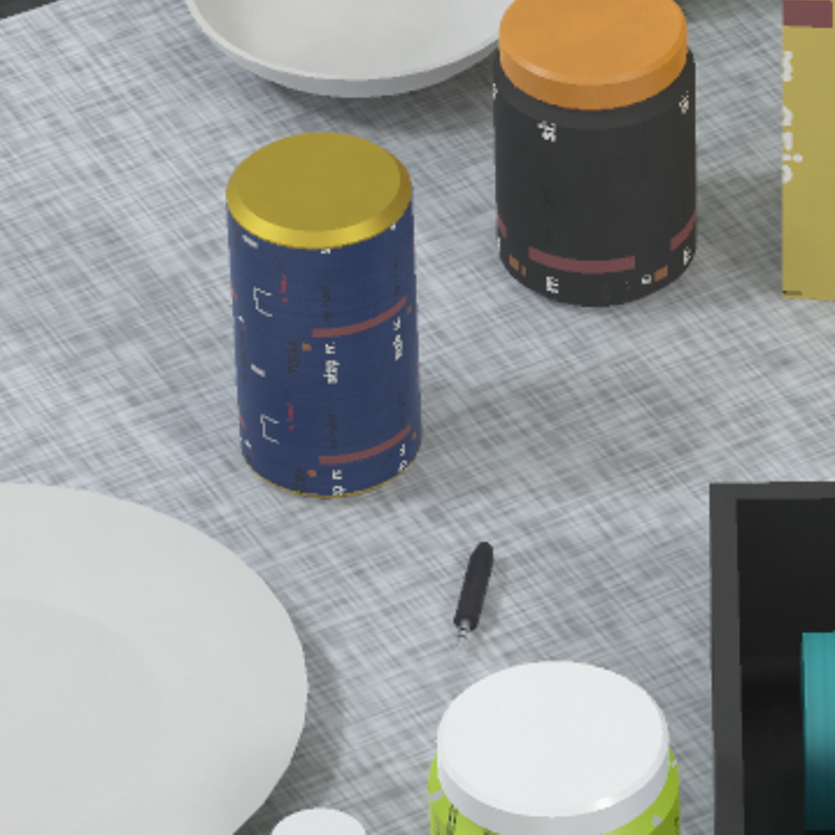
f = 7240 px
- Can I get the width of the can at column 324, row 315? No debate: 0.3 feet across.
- 0.3 feet
